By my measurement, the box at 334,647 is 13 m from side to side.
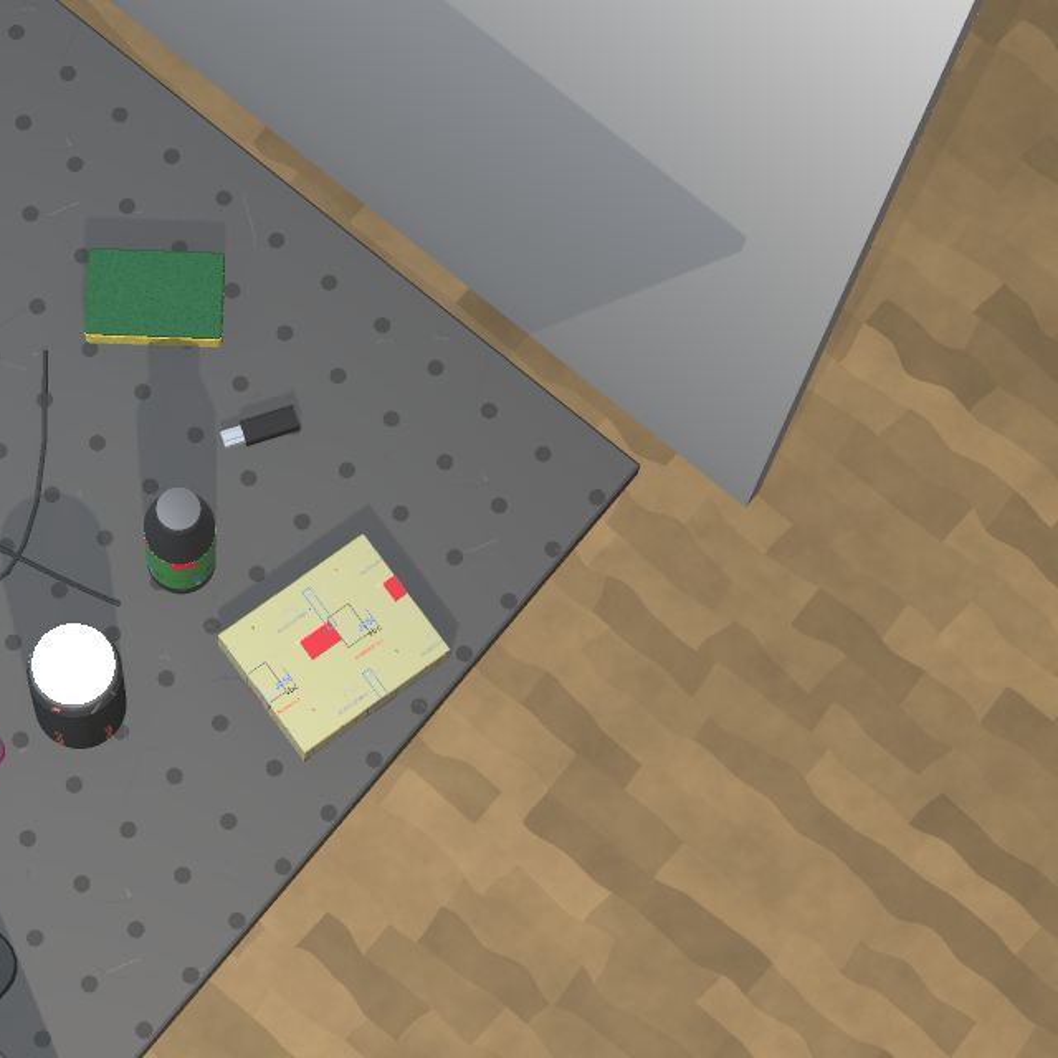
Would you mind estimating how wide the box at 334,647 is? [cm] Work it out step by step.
13 m can't be right, so I'll go by the picture.
Distance ≈ 297.0 cm
Edge pixels: (260, 698), (409, 593)
Size in pixels = √((409 − 260)² + (698 − 593)²) = 182 px
Focal length ≈ 4250 px
Real size = distance × size in pixels / focal length = 297.0 × 182 / 4250 = 12.7 cm
